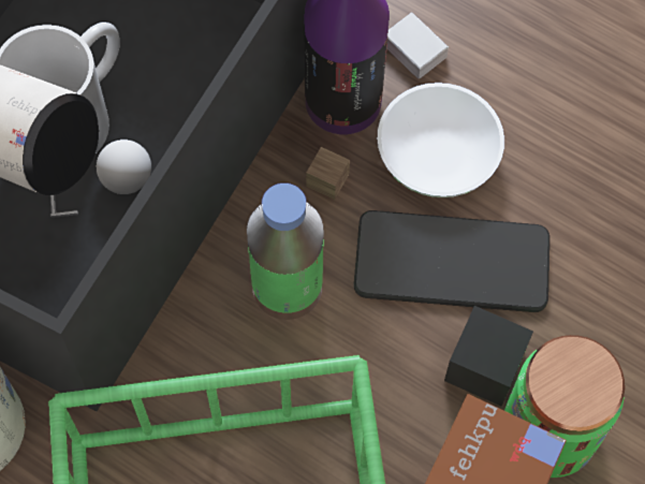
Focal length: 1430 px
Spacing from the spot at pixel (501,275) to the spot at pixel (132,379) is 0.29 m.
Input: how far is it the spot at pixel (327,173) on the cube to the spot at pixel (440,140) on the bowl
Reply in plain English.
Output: The spot at pixel (327,173) on the cube and the spot at pixel (440,140) on the bowl are 0.102 m apart.
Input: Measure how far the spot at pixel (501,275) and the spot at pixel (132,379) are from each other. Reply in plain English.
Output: The segment joining the spot at pixel (501,275) and the spot at pixel (132,379) has a length of 0.29 m.
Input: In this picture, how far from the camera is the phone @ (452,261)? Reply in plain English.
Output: The camera is separated from the phone @ (452,261) by 1.101 m.
